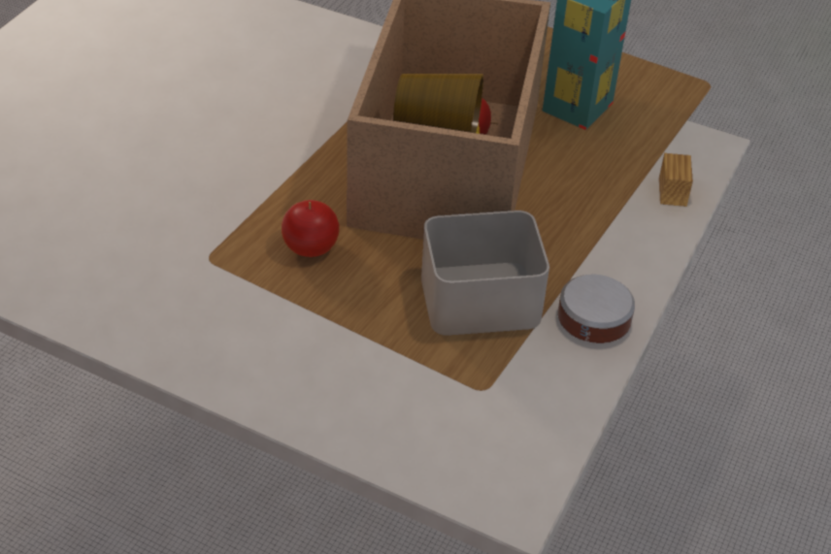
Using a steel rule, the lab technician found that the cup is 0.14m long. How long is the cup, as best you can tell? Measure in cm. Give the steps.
True span = 14.0 cm (your figure)
So the length is 14.0 cm.
